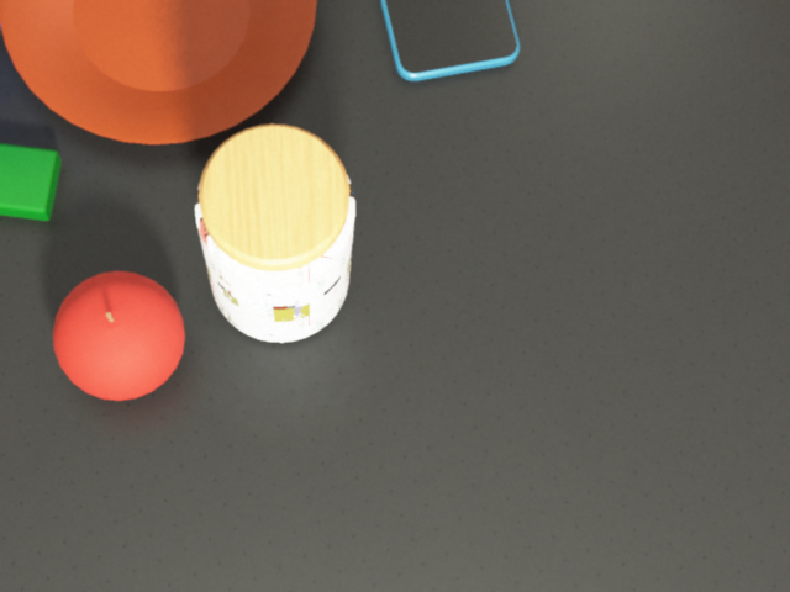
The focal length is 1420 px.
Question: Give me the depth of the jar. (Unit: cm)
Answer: 66.6

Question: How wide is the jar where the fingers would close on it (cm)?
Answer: 7.4

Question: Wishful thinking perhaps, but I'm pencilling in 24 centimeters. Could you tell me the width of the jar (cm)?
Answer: 7.4

